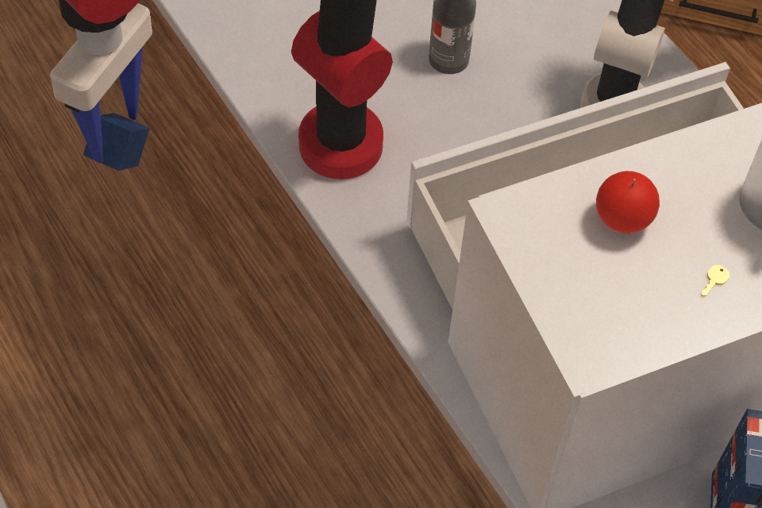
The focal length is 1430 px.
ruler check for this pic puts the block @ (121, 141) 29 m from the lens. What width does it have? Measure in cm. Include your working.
29 m can't be right, so I'll go by the picture.
Distance from the camera ≈ 161.2 cm
Edges: (101, 137), (142, 149)
Apparent span = √((142 - 101)² + (149 - 137)²) = 43 px
True span = distance from the camera × apparent span / focal length = 161.2 × 43 / 1430 = 4.8 cm
